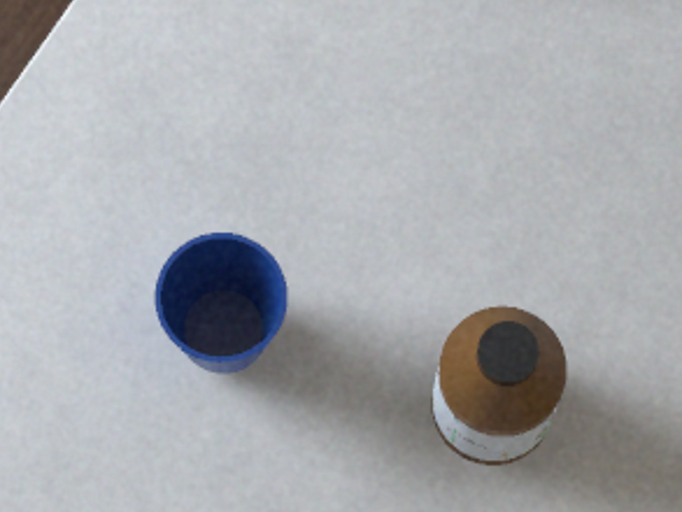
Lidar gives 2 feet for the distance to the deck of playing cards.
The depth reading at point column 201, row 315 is 7 feet.
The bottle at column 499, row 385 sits 6 feet from the camera.
